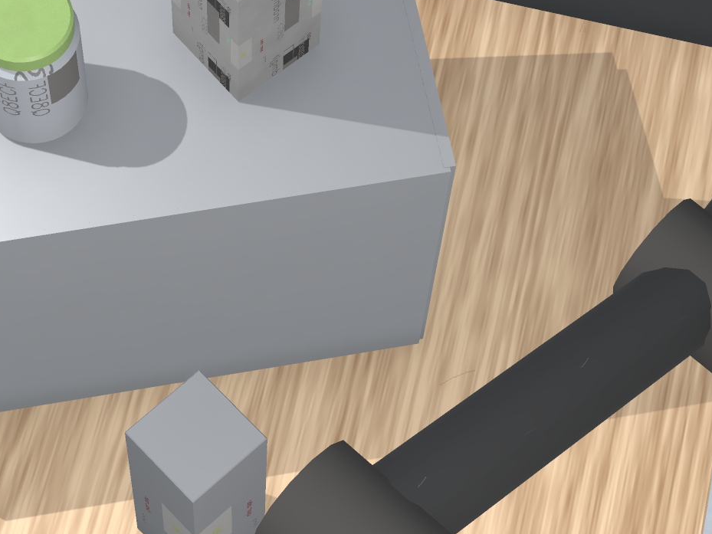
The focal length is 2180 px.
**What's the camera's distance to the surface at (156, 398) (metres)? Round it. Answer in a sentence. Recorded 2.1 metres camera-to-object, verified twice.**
The camera sees the surface at (156, 398) at a depth of 2.1 metres.

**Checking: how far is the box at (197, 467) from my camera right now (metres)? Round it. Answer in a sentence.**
Along the camera's viewing axis, the box at (197, 467) is 1.8 metres out.

